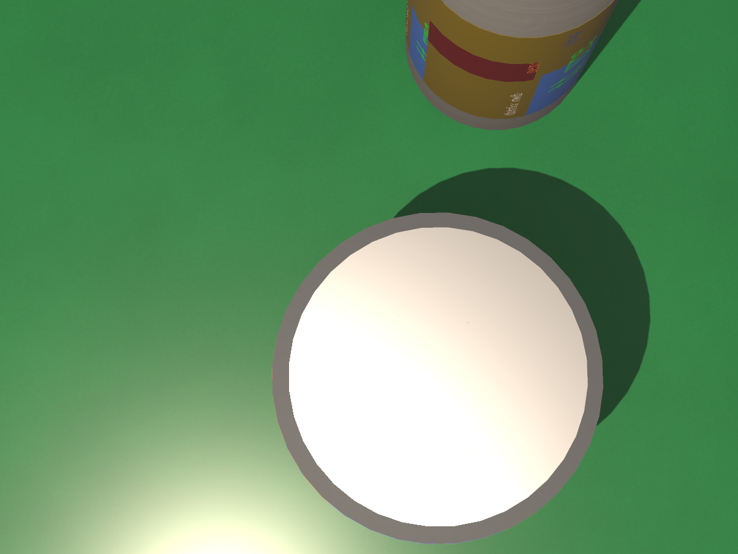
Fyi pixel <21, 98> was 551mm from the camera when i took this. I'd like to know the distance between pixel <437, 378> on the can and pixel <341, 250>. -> 45mm
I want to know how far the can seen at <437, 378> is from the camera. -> 399mm
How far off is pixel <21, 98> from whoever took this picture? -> 551mm
